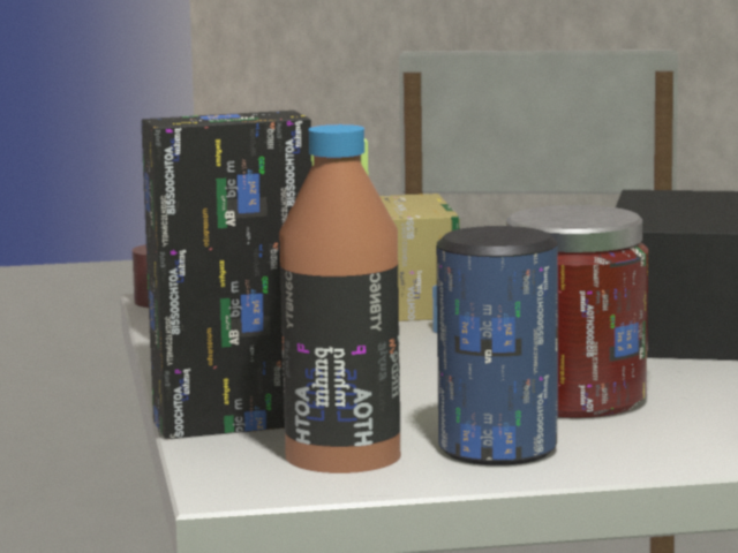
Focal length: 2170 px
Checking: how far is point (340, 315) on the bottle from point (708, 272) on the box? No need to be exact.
About 0.33 m.
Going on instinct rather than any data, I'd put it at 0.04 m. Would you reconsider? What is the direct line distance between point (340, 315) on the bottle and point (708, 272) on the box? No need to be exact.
About 0.33 m.
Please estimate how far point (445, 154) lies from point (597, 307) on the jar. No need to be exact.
About 2.09 m.
